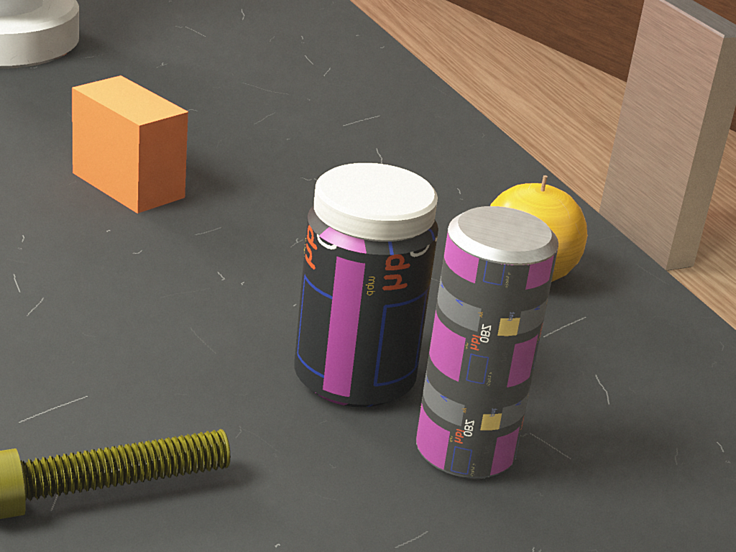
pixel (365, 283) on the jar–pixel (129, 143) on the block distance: 263 millimetres
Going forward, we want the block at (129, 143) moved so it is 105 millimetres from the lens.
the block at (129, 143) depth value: 868 millimetres
